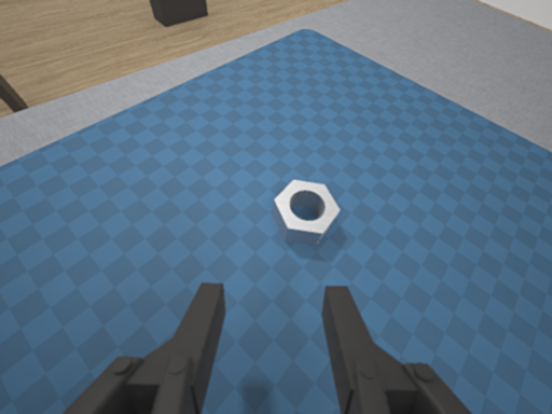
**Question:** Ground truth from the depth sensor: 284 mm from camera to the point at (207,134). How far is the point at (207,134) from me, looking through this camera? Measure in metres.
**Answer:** 0.284 metres

